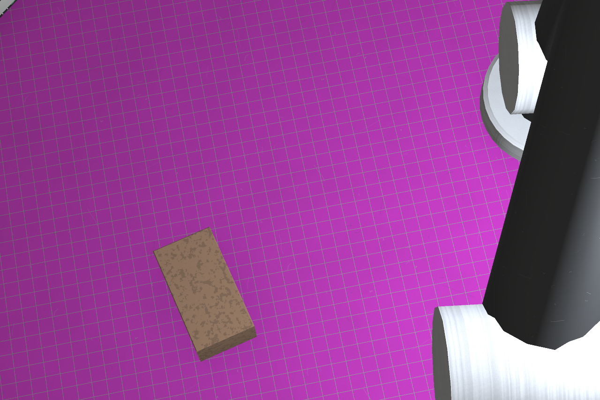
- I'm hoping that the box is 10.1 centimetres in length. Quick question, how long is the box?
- Approximately 11 centimetres.
